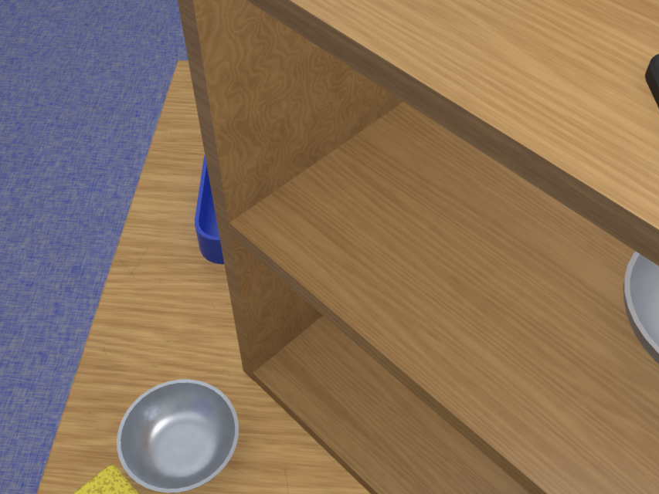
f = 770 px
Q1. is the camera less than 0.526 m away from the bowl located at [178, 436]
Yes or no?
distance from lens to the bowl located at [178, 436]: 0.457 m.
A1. yes

